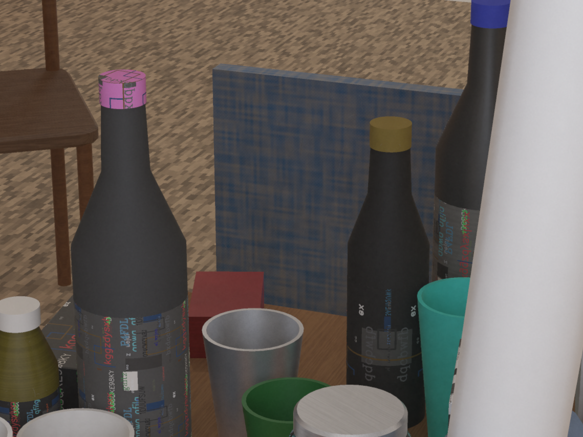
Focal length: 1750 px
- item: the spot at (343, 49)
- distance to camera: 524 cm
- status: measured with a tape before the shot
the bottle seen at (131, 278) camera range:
112 cm
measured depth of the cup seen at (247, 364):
122 cm
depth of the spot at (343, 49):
524 cm
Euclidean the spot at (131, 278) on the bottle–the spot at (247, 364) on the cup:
14 cm
